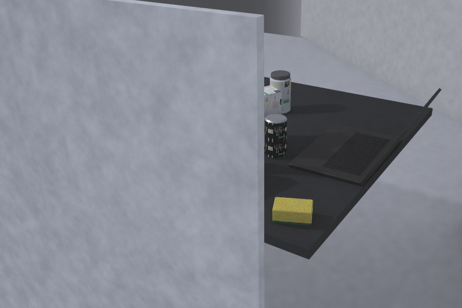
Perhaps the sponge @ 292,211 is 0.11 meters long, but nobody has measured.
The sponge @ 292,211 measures 0.07 meters across.
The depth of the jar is 1.79 meters.
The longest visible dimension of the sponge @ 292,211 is 0.09 meters.
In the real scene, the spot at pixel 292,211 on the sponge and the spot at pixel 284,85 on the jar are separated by 0.69 meters, point to point.
